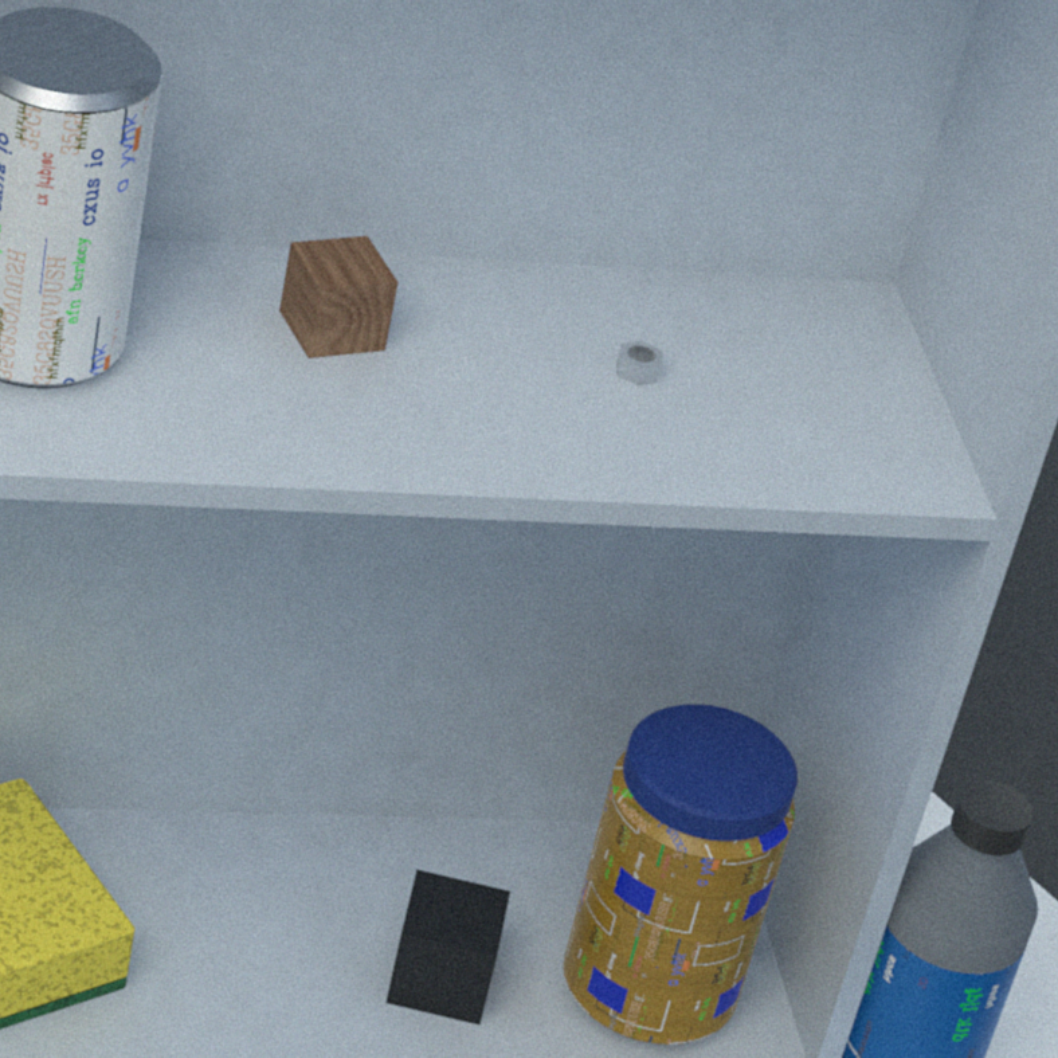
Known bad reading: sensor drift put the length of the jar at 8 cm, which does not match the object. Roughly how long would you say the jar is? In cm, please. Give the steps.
Depth ≈ 143.6 cm
Endpoints: (629, 1037), (730, 709)
Span in the image = sqrt((730 - 629)^2 + (1037 - 709)^2) = 343 px
Focal length ≈ 3510 px
Physical span = depth * span in the image / focal length = 143.6 * 343 / 3510 = 14.0 cm
